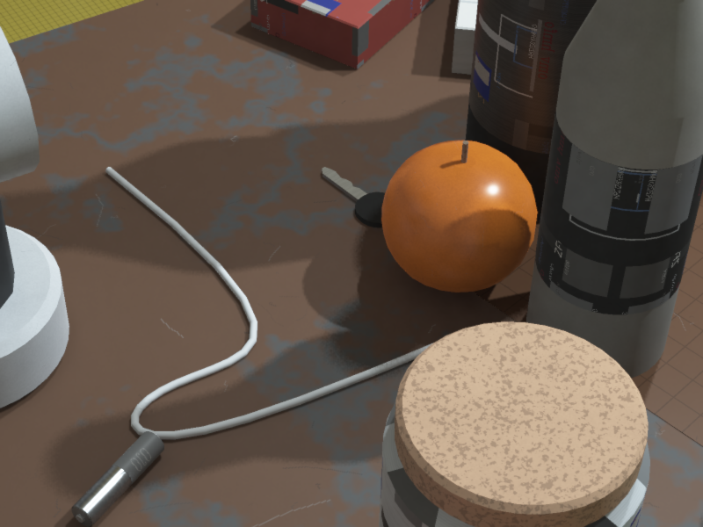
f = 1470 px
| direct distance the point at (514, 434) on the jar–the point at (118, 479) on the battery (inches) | 7 |
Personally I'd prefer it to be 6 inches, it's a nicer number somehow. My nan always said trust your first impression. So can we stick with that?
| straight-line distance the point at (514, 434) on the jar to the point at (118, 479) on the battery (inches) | 7 |
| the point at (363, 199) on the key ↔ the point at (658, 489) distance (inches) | 8 |
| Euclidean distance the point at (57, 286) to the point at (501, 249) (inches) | 7 |
